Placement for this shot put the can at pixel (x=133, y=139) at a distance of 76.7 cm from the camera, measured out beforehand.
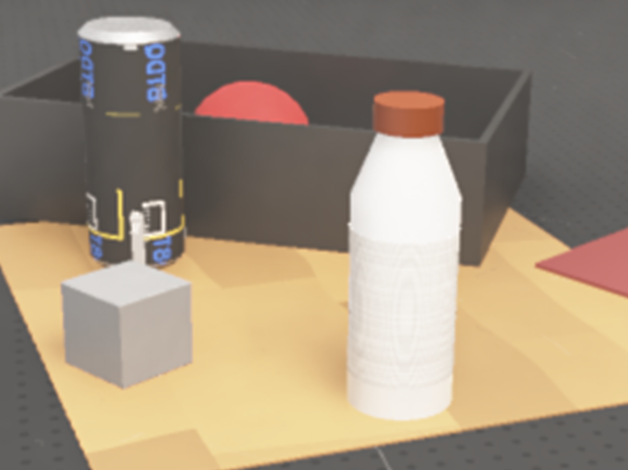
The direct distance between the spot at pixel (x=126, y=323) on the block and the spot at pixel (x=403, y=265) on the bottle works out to 13.4 cm.
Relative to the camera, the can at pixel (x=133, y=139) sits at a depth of 76.7 cm.
